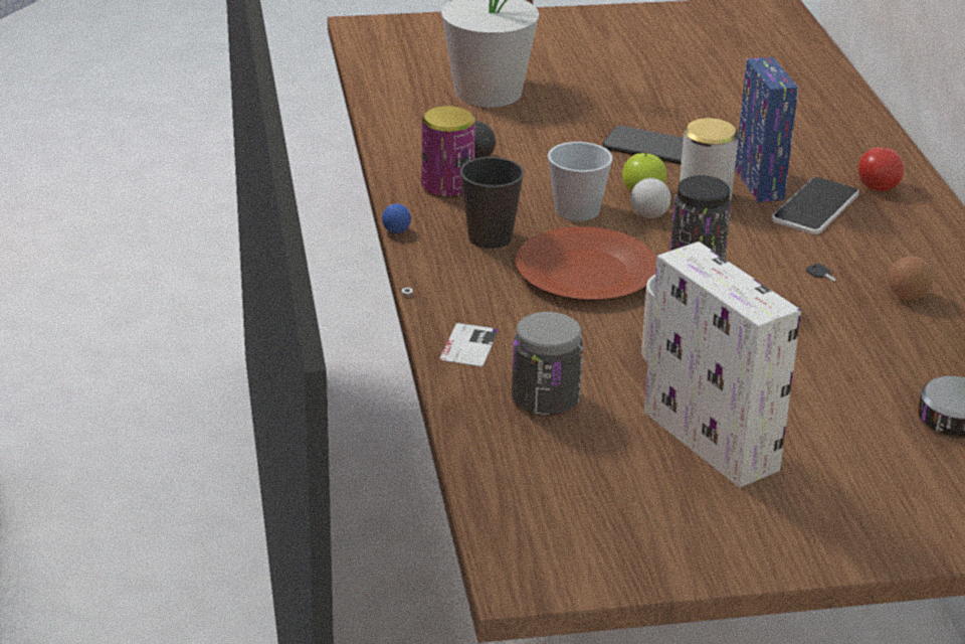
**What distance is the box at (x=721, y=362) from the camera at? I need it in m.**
2.1 m.

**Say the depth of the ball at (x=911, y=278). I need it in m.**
2.4 m.

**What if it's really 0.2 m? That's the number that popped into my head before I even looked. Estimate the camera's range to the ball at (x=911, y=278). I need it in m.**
2.4 m.

